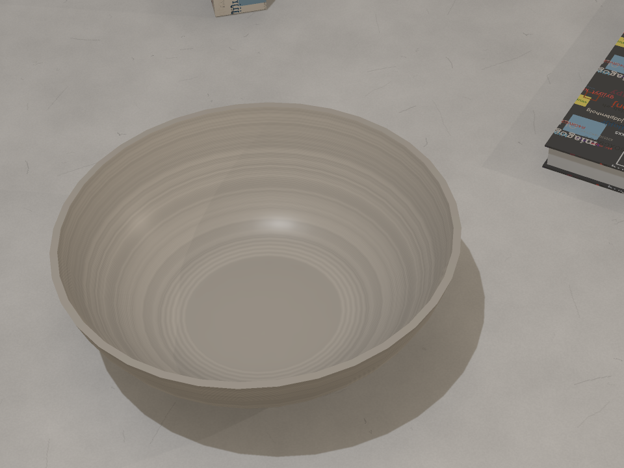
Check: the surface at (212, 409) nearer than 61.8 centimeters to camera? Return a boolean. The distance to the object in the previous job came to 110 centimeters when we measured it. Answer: true
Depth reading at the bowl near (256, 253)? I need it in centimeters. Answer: 52.5 centimeters
